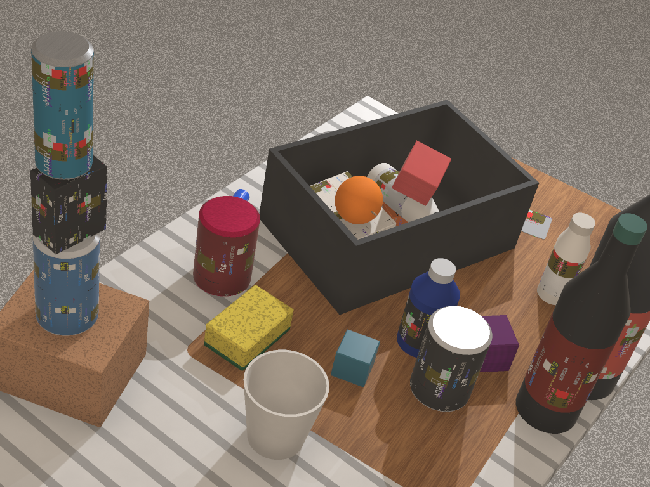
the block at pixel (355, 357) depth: 124.2 cm
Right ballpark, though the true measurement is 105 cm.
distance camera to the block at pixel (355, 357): 105 cm
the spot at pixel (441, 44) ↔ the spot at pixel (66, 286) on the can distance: 233.1 cm
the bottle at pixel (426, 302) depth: 106.1 cm
